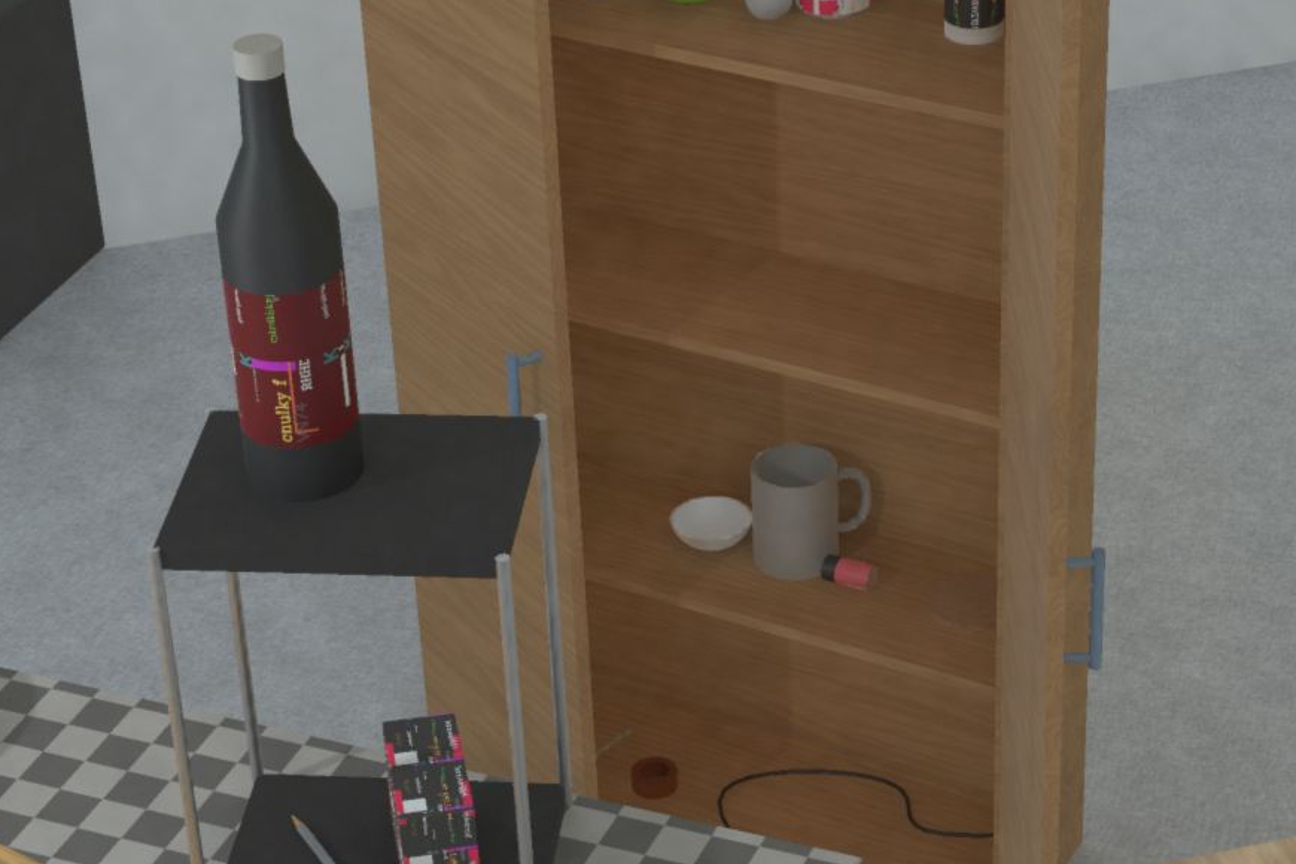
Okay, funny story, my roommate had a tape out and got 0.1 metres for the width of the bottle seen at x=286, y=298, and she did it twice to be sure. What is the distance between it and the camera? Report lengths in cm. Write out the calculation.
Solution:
Actual size ~ 10.0 cm (from the question)
Endpoints: (222, 273), (342, 261)
Size in the image = sqrt((342 - 222)**2 + (273 - 261)**2) = 121 px
Focal length ~ 3460 px
Distance = focal length * actual size / size in the image = 3460 * 10.0 / 121 = 286.0 cm
